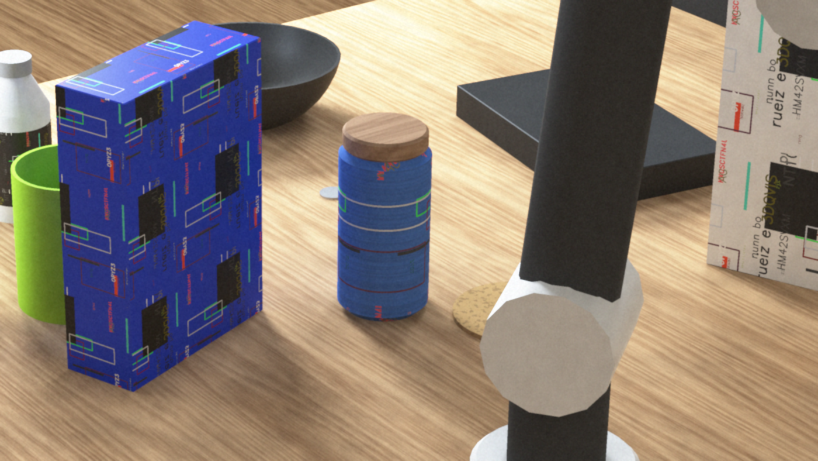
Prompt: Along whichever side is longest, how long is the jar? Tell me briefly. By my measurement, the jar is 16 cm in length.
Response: It's 16 cm.

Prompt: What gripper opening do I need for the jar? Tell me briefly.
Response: 7 cm

